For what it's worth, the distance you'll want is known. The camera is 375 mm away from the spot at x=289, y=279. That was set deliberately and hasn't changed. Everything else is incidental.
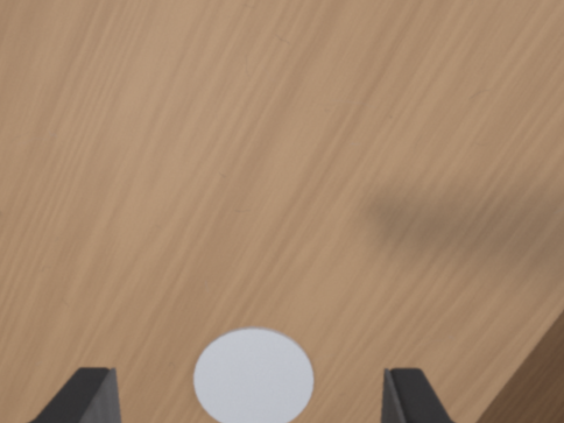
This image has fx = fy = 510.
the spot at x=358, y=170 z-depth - 350 mm
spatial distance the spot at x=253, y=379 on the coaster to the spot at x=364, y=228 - 147 mm
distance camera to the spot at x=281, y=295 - 379 mm
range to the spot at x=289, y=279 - 375 mm
